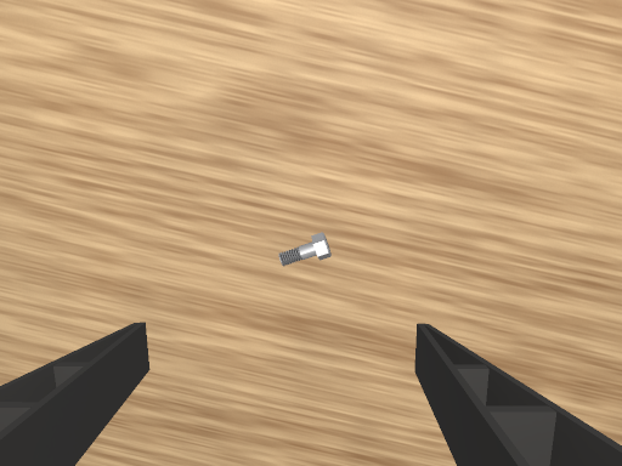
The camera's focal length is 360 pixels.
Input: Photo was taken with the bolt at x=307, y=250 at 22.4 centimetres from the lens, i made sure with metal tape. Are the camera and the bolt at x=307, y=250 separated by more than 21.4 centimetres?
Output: Yep.
